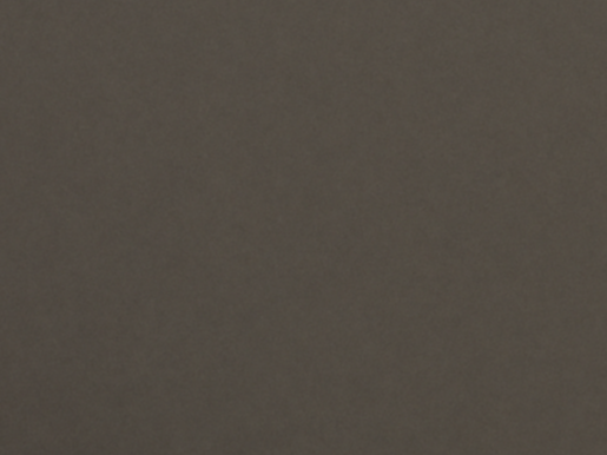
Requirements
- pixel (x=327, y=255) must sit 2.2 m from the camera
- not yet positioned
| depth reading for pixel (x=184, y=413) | 1.66 m. |
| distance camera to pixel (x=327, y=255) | 1.61 m. |
